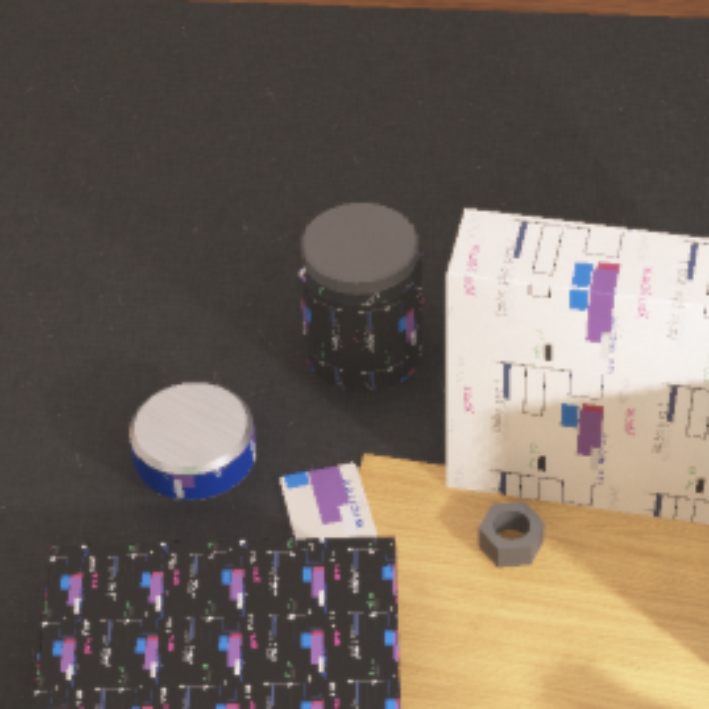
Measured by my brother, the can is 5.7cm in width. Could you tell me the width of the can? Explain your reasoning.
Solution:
Physical size: about 5.7 cm (from the question)
No estimate is needed, so the answer is 5.7 cm.
